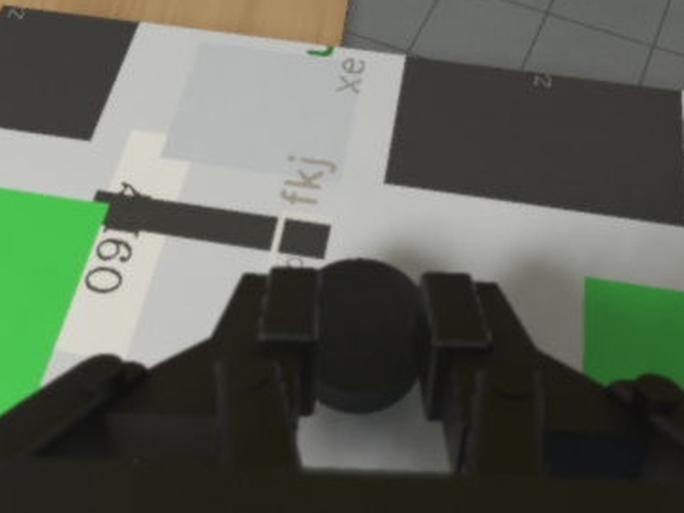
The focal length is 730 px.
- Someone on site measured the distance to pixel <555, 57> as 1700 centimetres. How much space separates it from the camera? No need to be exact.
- About 17 centimetres, going by the photo. Is 1700 centimetres a typo?
